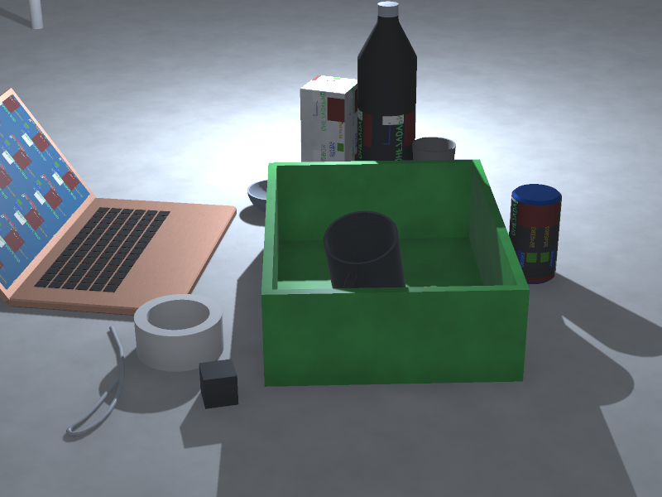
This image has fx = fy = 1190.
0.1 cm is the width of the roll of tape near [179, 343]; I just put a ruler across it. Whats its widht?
About 0.1 meters, going by the photo. Is 0.1 cm a typo?

